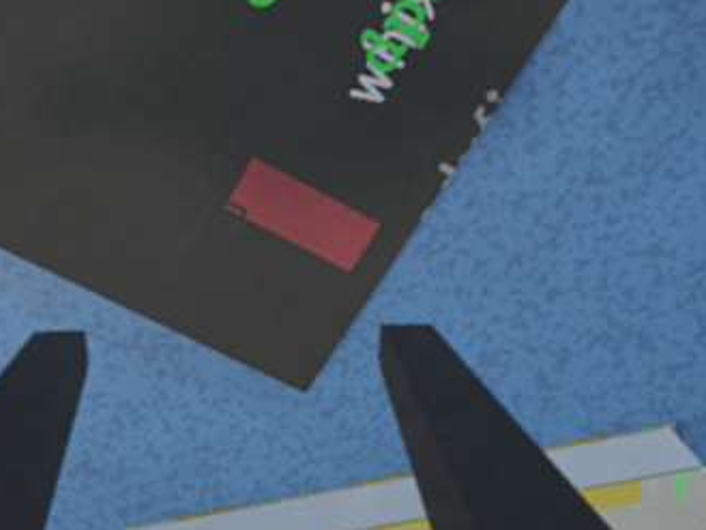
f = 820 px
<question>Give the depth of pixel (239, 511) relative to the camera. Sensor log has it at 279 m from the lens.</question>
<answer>I think there's been a mix-up: it looks like 279 mm, not 279 m.</answer>
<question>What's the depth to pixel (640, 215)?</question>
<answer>260 mm.</answer>
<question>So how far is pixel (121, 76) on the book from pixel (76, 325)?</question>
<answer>81 mm.</answer>
